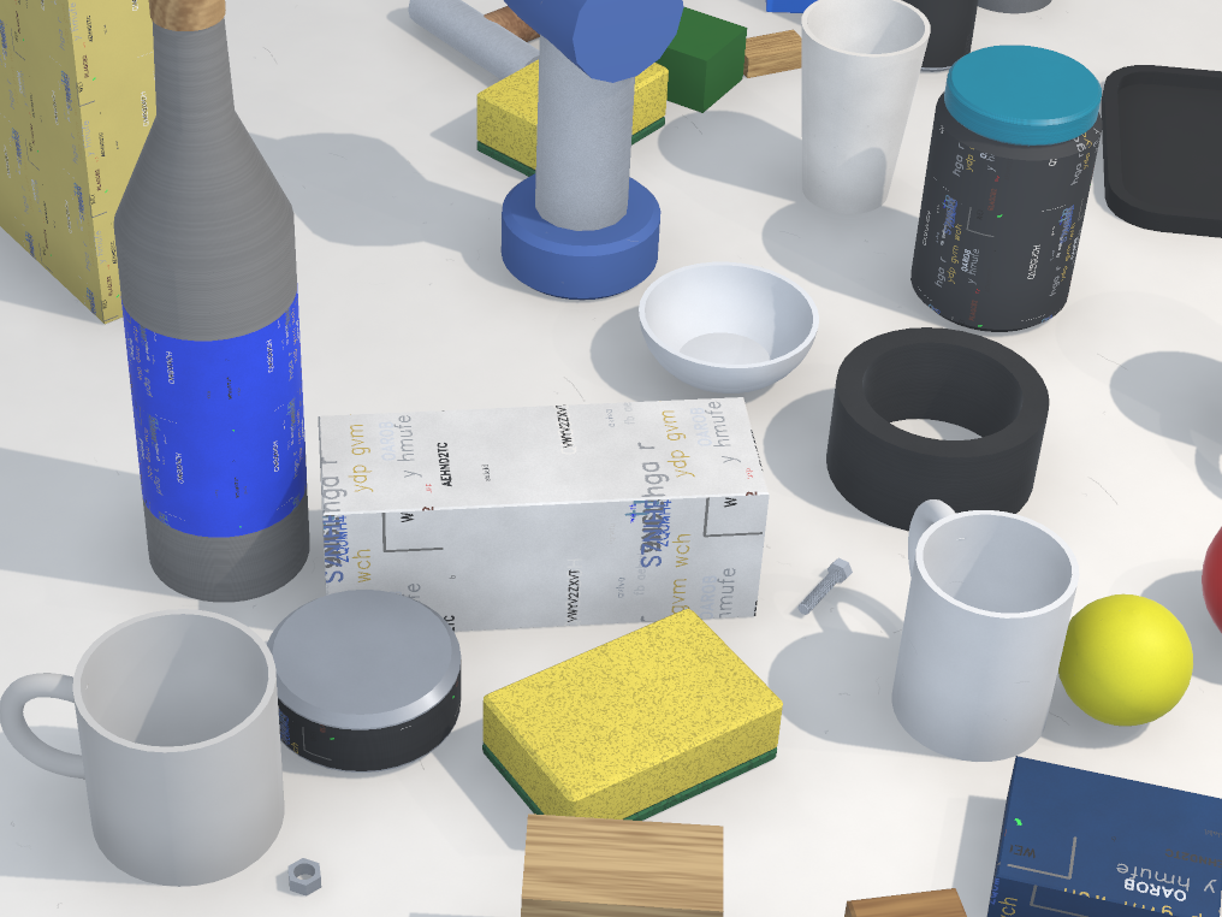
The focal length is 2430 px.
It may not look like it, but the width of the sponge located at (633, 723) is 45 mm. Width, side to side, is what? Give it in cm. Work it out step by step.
True size ≈ 4.5 cm (given)
Answer: 4.5 cm
